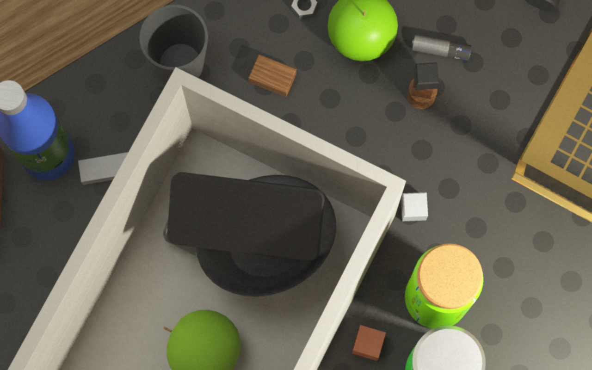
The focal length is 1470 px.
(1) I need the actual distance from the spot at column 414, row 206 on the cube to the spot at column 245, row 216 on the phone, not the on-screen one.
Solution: Straight line: 0.21 m.
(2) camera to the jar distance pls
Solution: Estimated at 1.46 m.
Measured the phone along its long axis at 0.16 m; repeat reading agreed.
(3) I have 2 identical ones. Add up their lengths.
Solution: Going by the figure you gave, it's 0.32 m.
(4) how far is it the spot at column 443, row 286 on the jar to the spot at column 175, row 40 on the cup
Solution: It comes to 0.44 m.
